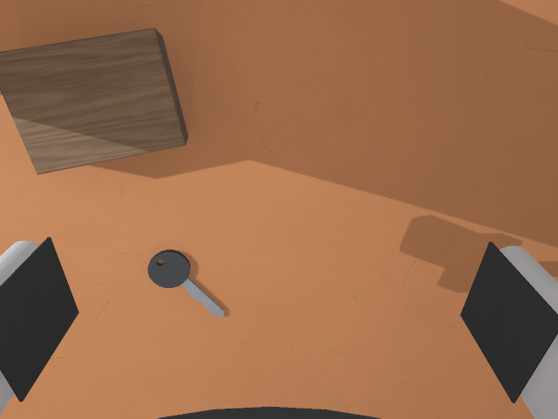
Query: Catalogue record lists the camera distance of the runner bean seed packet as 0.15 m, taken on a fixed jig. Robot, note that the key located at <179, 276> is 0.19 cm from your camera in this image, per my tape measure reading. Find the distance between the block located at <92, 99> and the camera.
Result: I'd say 0.133 m.
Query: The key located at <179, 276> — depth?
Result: That 0.19 cm doesn't fit this picture. I'd estimate 0.193 m.
